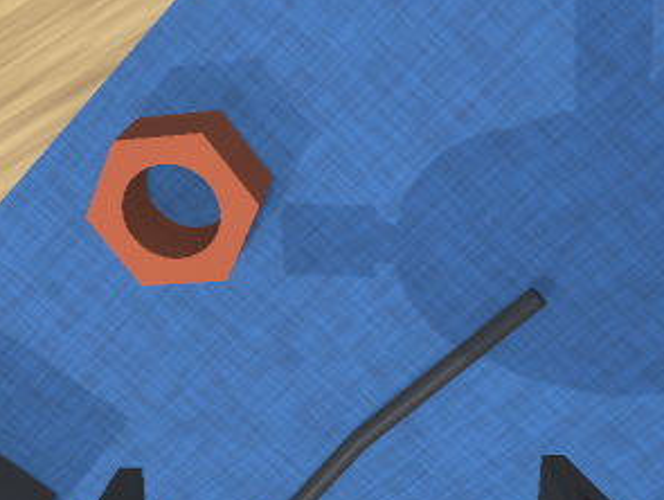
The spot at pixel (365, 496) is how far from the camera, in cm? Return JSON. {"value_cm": 28}
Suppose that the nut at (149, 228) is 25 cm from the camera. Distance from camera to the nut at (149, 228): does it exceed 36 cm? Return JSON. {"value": false}
